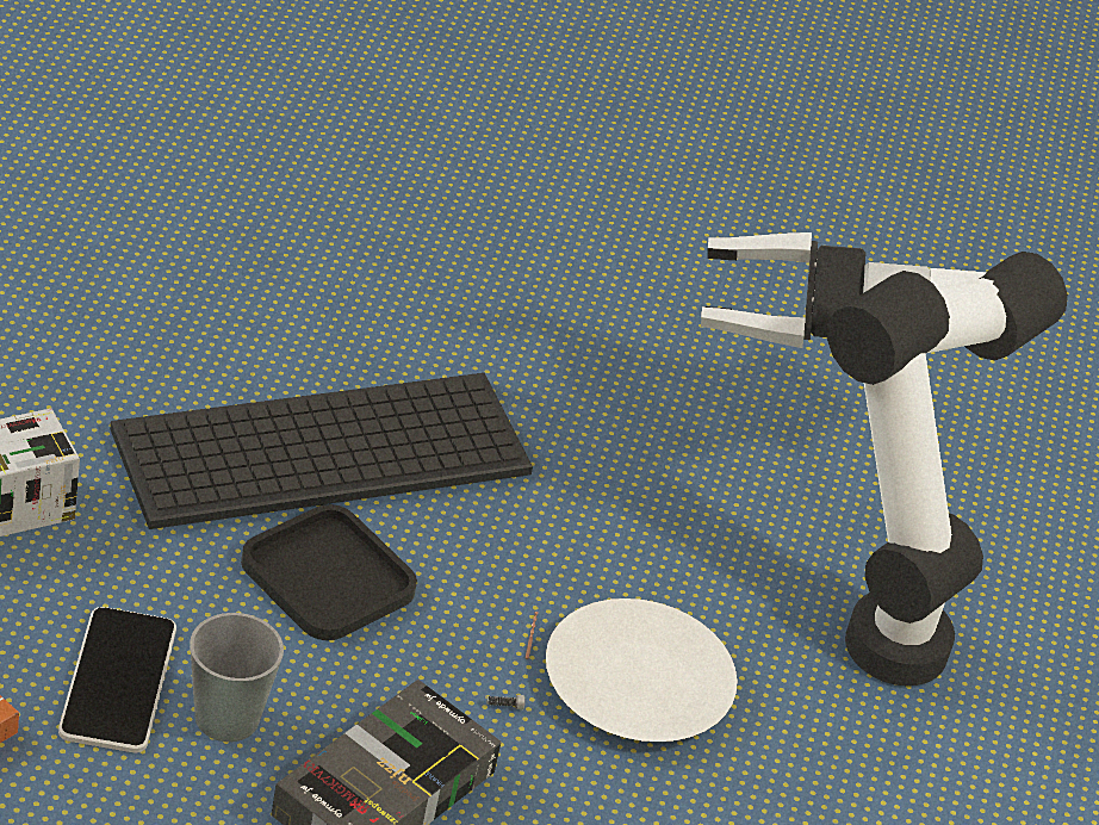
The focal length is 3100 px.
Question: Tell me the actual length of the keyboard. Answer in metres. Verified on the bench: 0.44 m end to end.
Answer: 0.44 m end to end.

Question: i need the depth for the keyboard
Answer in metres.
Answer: 3.4 m from the camera.

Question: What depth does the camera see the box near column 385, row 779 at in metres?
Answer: Depth: 3.03 m.

